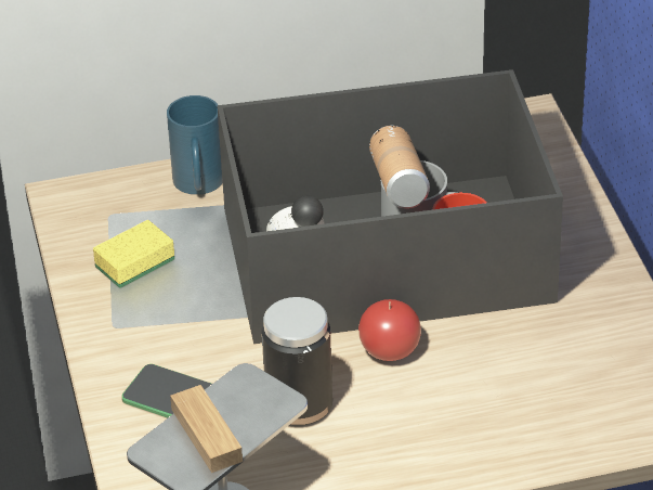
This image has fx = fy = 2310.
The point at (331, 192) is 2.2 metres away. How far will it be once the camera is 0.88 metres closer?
1.32 metres.
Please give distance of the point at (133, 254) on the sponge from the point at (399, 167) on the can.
0.26 metres.
